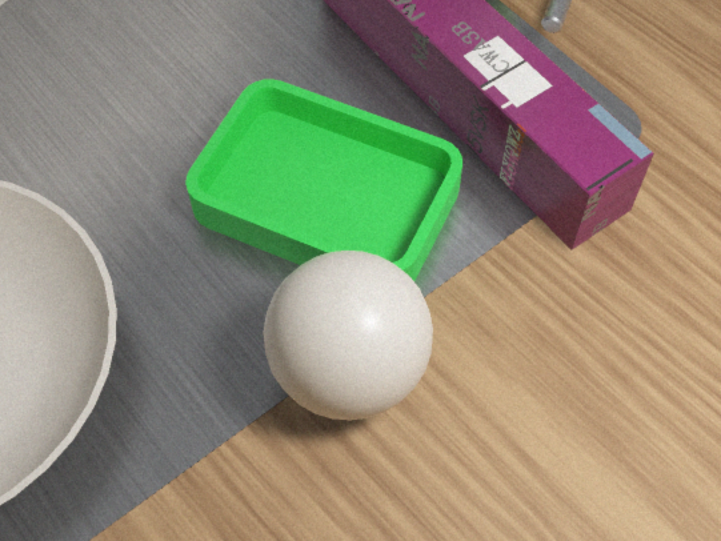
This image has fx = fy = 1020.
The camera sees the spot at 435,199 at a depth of 0.45 metres.
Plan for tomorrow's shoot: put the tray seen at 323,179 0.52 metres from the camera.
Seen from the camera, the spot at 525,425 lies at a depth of 0.42 metres.
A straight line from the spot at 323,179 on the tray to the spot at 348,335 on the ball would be 0.13 metres long.
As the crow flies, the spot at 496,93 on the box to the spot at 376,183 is 0.07 metres.
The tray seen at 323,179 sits 0.48 metres from the camera.
